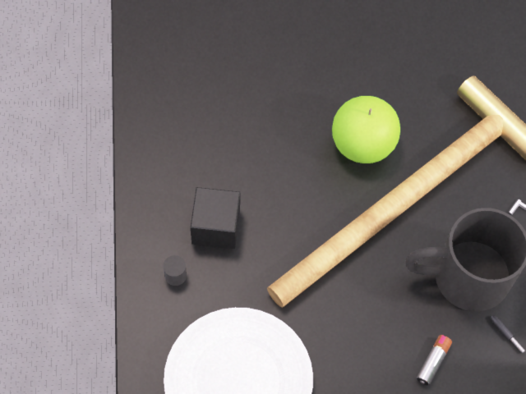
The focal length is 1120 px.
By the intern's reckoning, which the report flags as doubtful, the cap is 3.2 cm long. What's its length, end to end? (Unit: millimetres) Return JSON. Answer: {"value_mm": 30}
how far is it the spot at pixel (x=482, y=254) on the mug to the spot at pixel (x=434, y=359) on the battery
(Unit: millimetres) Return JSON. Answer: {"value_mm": 128}
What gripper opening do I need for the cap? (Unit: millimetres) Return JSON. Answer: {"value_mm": 21}
